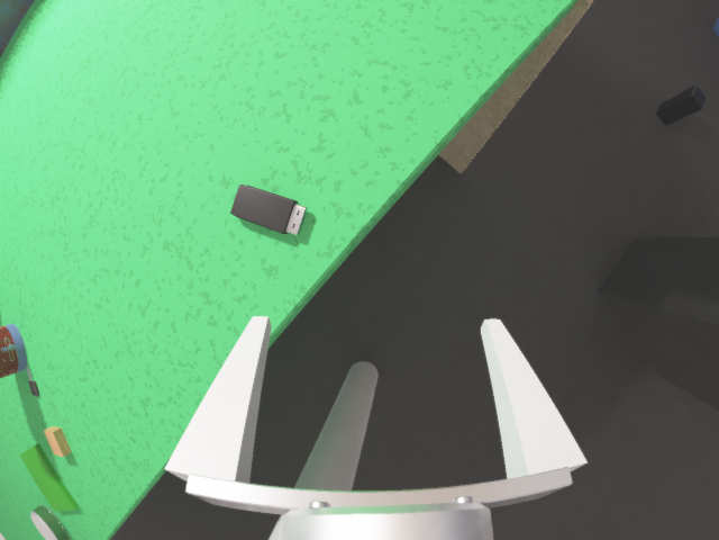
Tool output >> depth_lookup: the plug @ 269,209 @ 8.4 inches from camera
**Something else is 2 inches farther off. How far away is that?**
That would be 10.4 inches.

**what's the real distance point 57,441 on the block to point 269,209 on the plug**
I get 16 inches.

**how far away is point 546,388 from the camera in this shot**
That's 38.4 inches.

